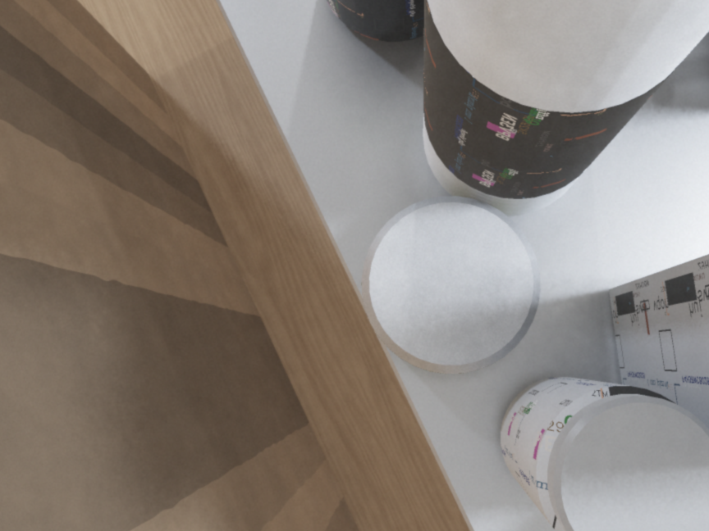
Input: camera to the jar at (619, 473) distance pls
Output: around 21.7 centimeters
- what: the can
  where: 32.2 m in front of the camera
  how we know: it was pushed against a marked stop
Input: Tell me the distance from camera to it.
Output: I think there's been a mix-up: it looks like 32.2 centimeters, not 32.2 m.
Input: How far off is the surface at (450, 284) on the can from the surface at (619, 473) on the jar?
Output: around 13 centimeters
